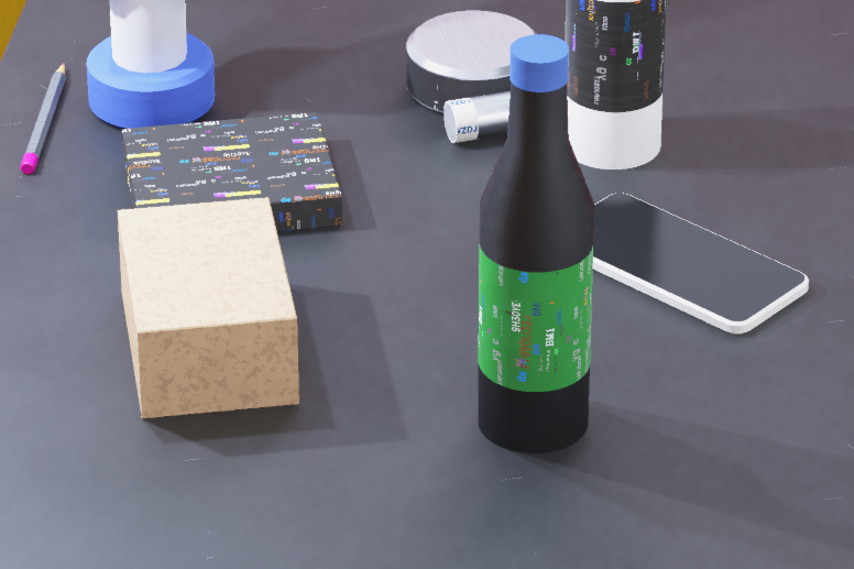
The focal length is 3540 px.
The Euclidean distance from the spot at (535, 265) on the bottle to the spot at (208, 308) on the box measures 19 cm.
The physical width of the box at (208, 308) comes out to 9 cm.
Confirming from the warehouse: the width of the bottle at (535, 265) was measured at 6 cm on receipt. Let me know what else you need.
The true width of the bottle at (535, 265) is 6 cm.
